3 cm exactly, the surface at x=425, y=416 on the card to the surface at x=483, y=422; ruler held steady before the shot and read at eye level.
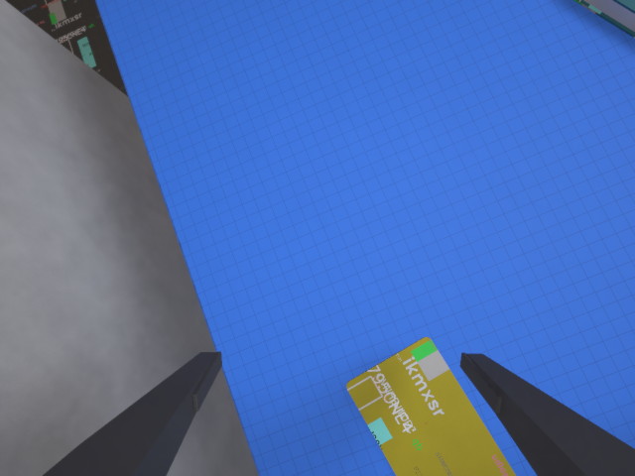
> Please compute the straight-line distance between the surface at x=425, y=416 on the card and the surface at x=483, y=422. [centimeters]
3
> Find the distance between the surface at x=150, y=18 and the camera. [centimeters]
18.9
